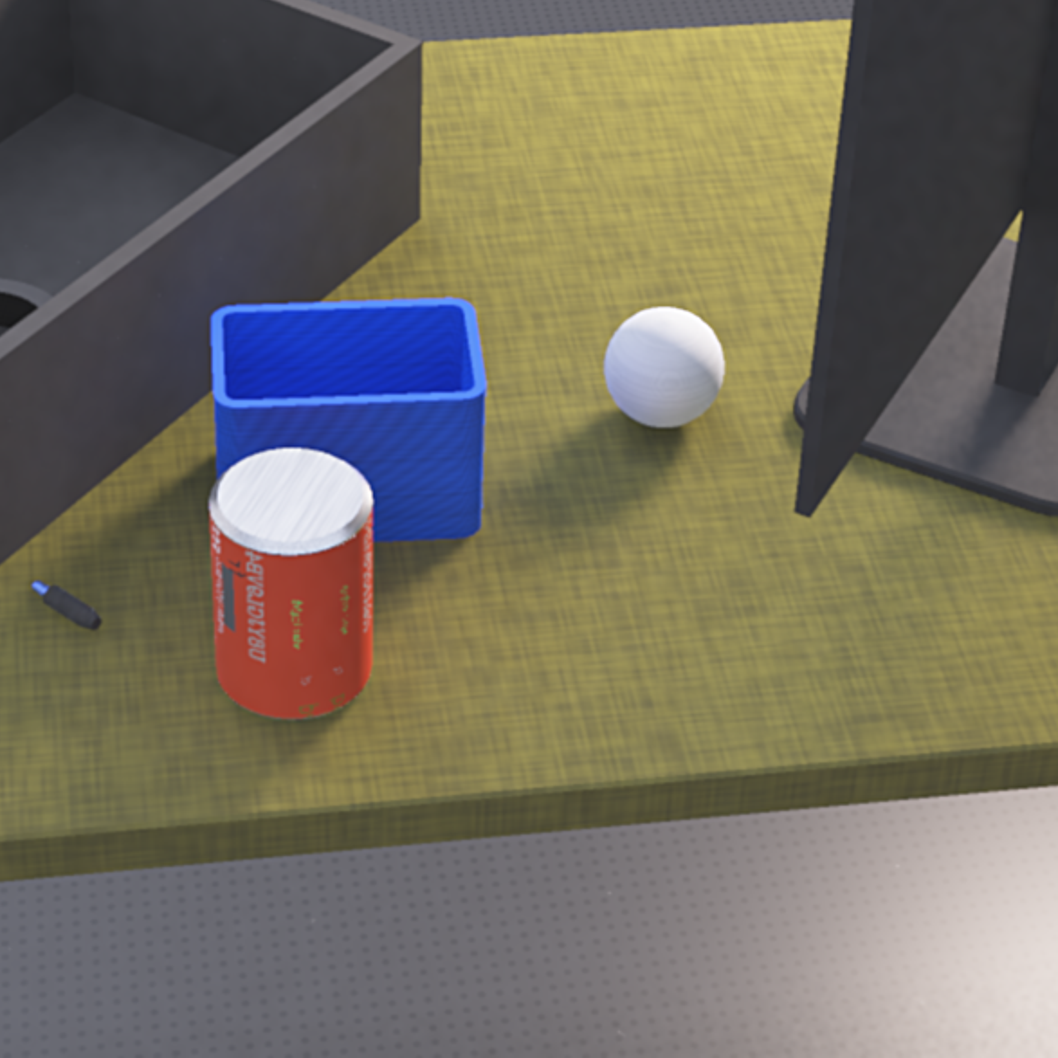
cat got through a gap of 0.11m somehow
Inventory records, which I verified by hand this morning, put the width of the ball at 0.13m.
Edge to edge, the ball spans 0.13m.
